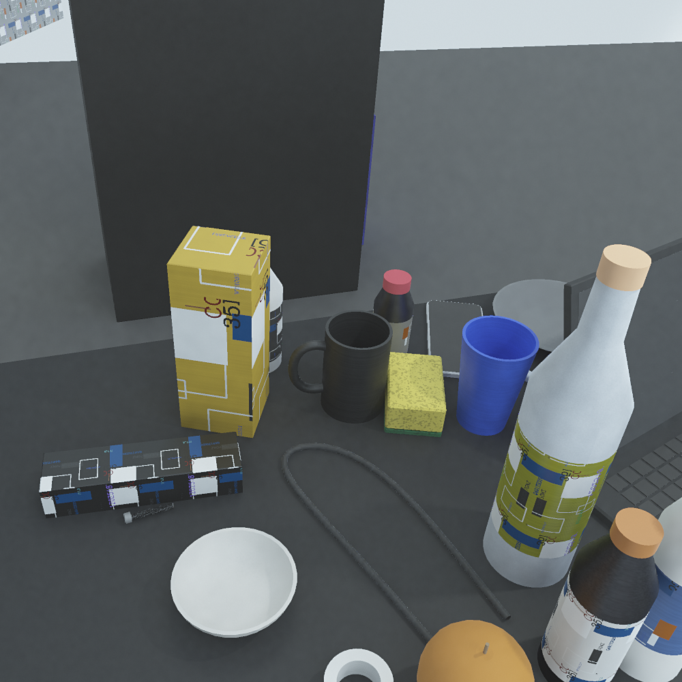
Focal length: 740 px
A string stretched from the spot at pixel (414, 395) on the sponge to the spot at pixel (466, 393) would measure 2 inches.
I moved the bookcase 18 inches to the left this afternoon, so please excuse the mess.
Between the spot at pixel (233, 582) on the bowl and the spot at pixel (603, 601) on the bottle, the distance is 11 inches.
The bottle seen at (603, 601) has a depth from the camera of 19 inches.
